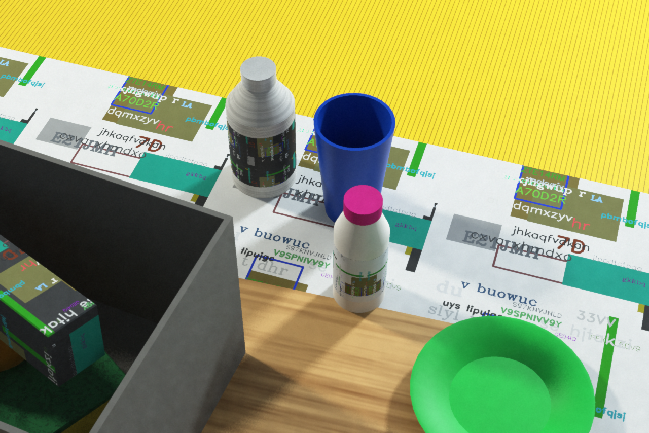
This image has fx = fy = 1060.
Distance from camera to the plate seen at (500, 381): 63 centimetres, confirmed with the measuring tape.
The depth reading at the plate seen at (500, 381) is 63 centimetres.
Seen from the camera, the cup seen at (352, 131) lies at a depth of 69.6 centimetres.
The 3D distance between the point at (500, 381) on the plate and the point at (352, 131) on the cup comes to 18.8 centimetres.
